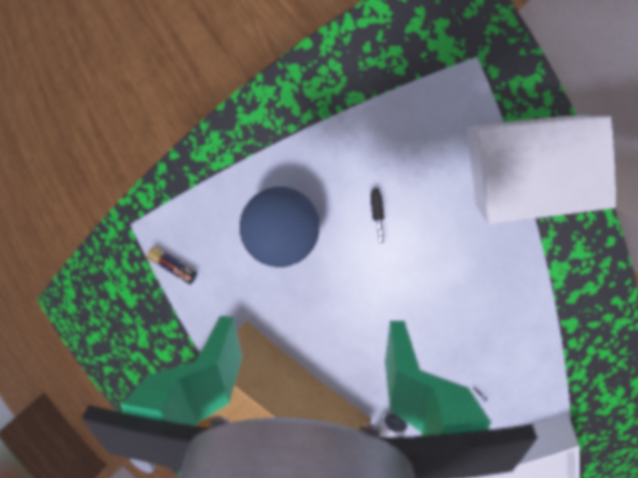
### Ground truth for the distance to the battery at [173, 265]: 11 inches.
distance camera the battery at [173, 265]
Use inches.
11 inches.

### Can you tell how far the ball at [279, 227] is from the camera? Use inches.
About 8 inches.

